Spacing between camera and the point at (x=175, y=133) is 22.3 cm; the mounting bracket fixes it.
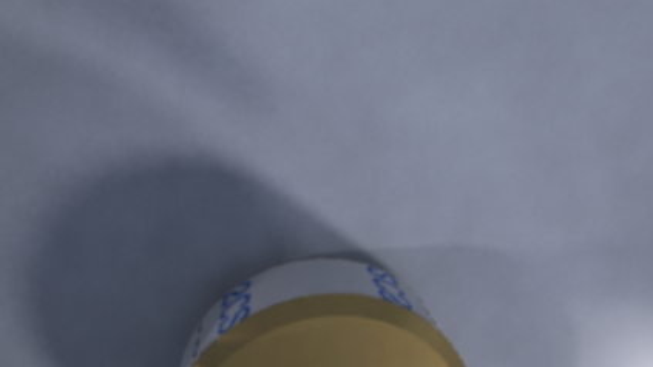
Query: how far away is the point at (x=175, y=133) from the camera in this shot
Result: 22.3 cm
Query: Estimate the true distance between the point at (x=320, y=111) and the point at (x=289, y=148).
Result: 1.9 cm
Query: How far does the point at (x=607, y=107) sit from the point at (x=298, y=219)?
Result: 13.6 cm
